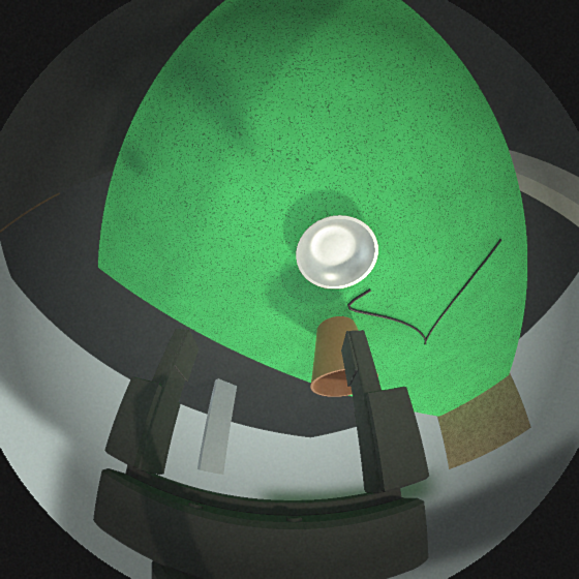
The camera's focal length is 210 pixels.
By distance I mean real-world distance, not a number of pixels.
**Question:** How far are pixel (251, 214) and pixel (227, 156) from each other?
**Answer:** 62 mm.

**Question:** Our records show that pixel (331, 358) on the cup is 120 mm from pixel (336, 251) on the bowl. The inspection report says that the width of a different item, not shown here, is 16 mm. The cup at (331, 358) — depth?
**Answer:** 224 mm.

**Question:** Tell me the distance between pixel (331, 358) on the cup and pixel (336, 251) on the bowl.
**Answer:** 120 mm.

